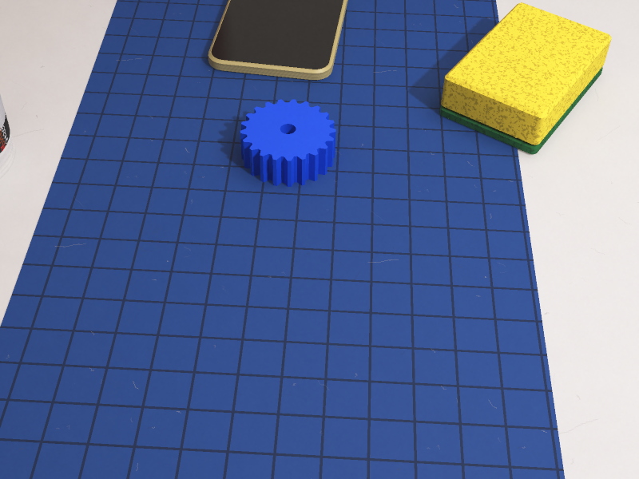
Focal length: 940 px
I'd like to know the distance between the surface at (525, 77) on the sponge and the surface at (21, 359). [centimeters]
roughly 31 cm
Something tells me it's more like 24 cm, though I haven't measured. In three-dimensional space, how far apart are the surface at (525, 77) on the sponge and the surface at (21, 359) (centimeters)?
roughly 31 cm
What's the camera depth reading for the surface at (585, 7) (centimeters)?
roughly 64 cm
